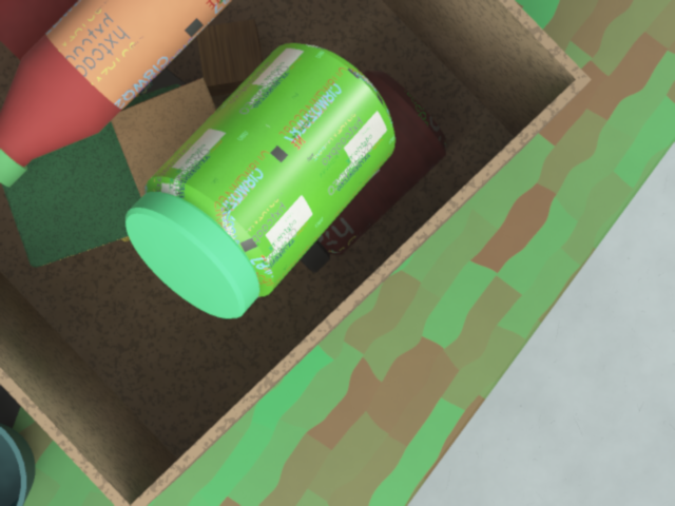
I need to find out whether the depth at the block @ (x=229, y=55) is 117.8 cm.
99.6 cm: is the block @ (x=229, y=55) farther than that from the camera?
No
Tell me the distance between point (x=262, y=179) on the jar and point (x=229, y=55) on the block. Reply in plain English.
Approximately 21.9 cm.
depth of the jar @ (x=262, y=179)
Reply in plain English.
It's roughly 66 cm from the lens.
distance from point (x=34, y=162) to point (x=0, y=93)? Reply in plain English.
Close to 13.5 cm.
